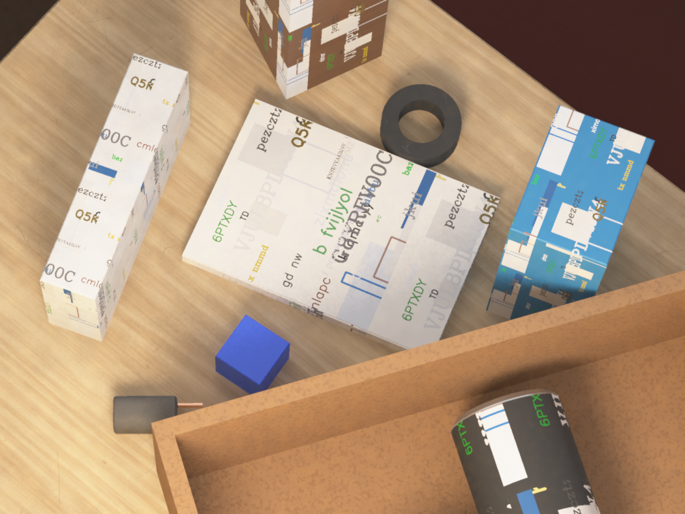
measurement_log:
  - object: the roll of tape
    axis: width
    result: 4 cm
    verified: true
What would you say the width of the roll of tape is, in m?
0.04
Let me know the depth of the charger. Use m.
1.24
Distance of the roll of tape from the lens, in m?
1.3
